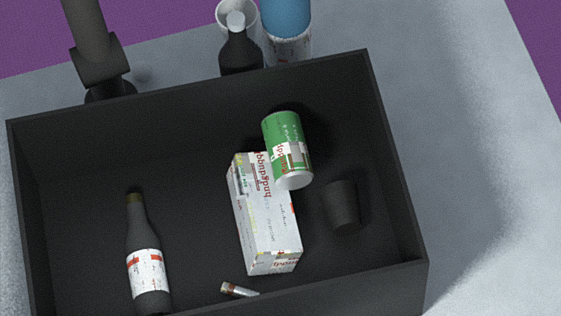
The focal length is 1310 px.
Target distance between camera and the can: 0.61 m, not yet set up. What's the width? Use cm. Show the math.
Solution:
Depth ≈ 218.2 cm
Edge pixels: (268, 154), (306, 145)
Apparent size = sqrt((306 - 268)^2 + (154 - 145)^2) = 39 px
True size = depth * apparent size / focal length = 218.2 * 39 / 1310 = 6.5 cm
